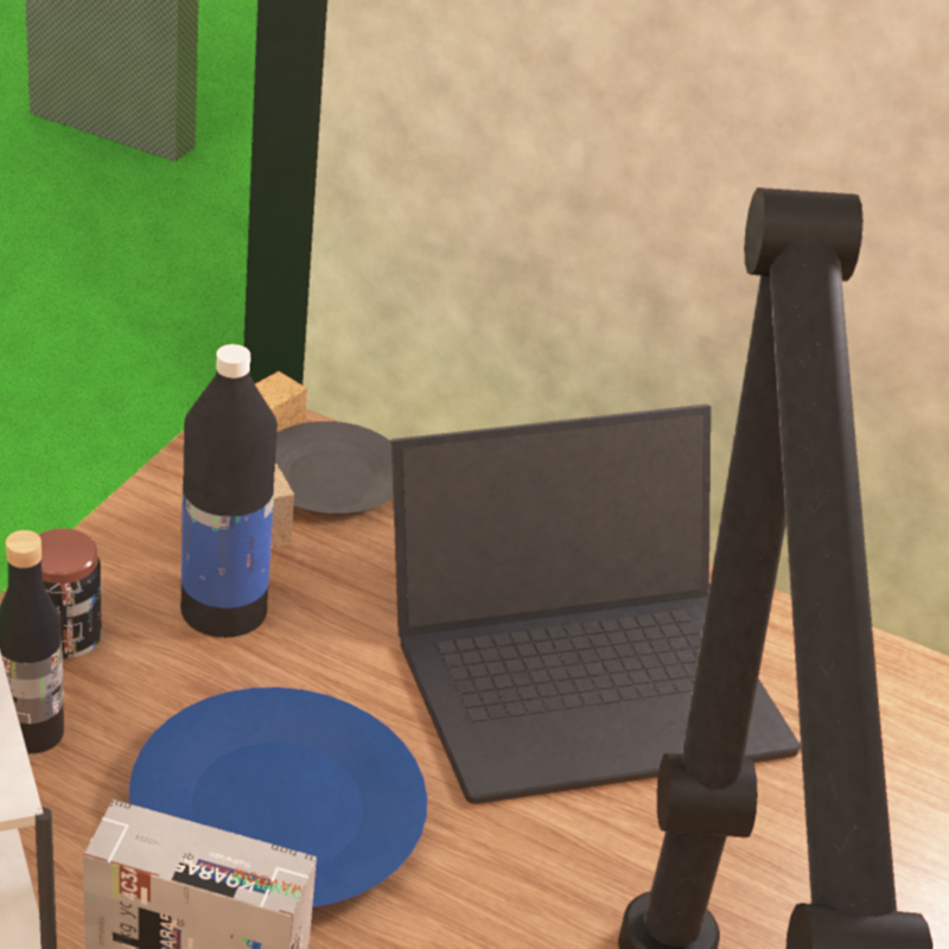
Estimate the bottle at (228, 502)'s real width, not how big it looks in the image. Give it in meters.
0.09

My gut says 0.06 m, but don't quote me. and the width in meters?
0.09

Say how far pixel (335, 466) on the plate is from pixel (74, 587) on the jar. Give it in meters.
0.42

